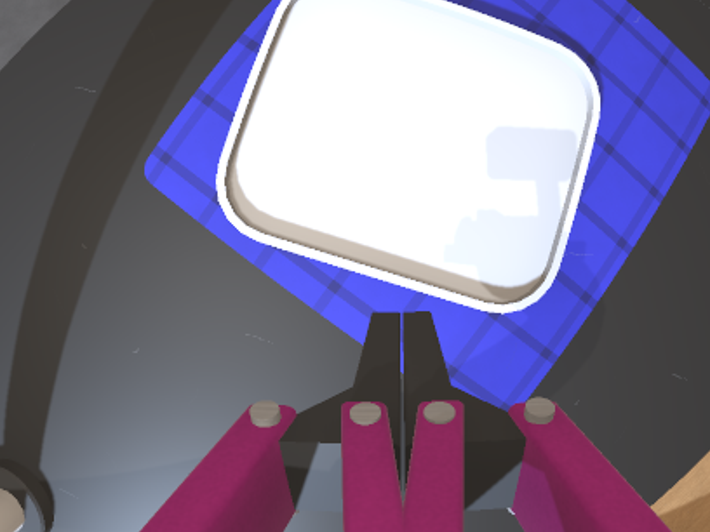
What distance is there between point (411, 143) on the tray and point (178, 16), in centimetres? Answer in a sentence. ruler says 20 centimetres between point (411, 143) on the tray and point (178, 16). As the crow flies, point (411, 143) on the tray to point (178, 16) is 20 centimetres.
